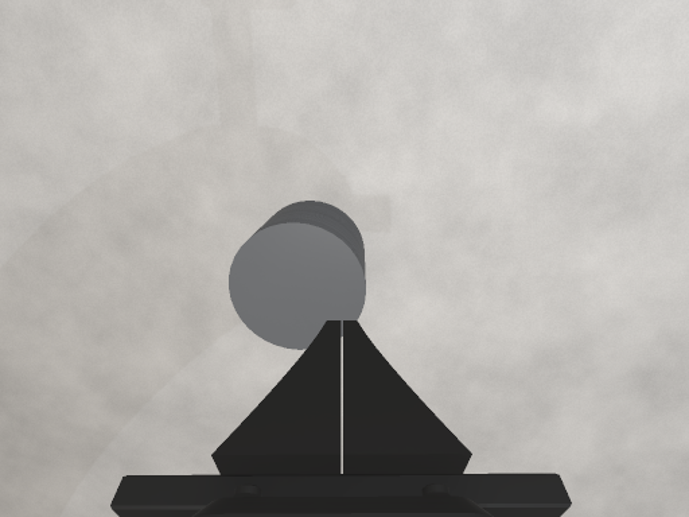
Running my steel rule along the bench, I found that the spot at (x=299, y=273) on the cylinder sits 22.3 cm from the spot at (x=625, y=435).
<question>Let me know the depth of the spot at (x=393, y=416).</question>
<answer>7.7 cm</answer>
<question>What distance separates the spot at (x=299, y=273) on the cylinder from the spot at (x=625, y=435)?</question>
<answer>22.3 cm</answer>
